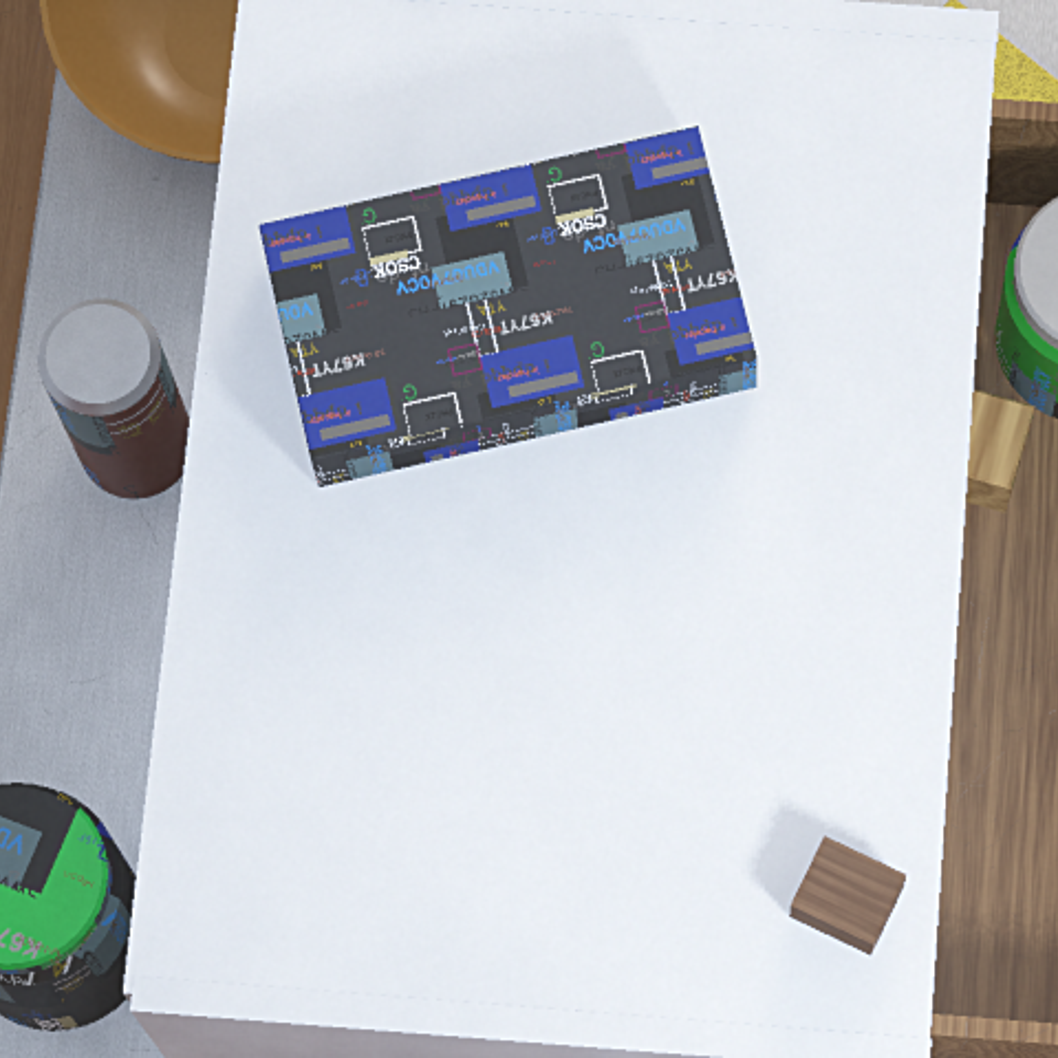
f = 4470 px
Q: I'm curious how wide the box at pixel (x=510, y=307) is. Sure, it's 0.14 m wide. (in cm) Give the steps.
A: Physical span = 14.0 cm (from the question)
So the width is 14.0 cm.
